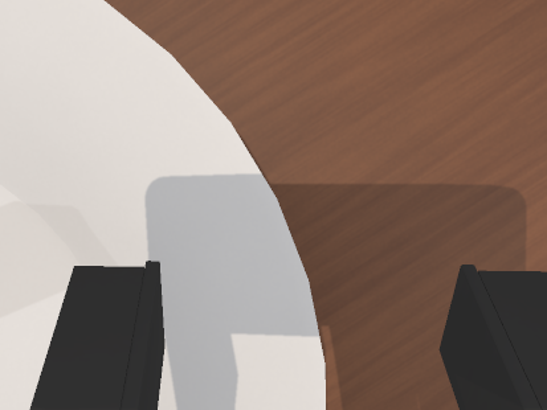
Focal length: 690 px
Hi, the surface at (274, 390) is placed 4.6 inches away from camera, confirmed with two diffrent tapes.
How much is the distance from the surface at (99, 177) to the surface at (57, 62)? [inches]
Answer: 0.8 inches
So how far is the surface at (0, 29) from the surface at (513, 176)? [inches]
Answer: 3.8 inches
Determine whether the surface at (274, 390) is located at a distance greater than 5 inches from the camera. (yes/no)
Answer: no
